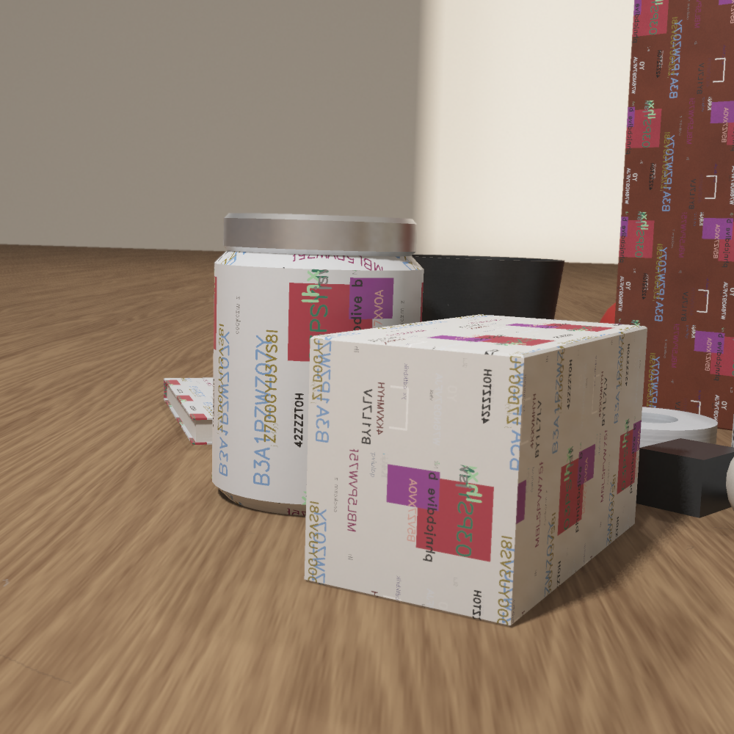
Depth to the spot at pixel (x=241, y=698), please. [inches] About 9.7 inches
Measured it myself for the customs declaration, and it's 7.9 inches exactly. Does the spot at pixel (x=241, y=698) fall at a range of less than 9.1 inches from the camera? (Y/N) Y
